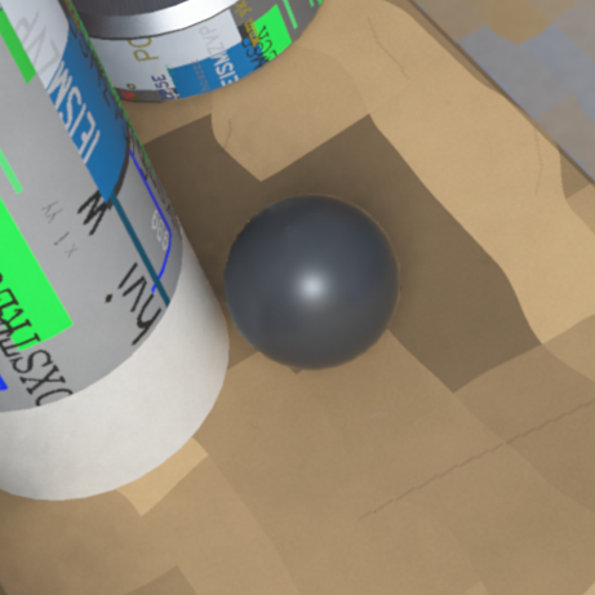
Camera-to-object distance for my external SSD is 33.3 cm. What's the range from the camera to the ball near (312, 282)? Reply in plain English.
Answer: The camera is separated from the ball near (312, 282) by 56.4 cm.
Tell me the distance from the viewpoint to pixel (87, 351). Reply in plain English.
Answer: Relative to the camera, pixel (87, 351) sits at a depth of 55.3 cm.
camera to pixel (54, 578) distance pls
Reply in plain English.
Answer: In camera coordinates, pixel (54, 578) has a depth of 58.1 cm.
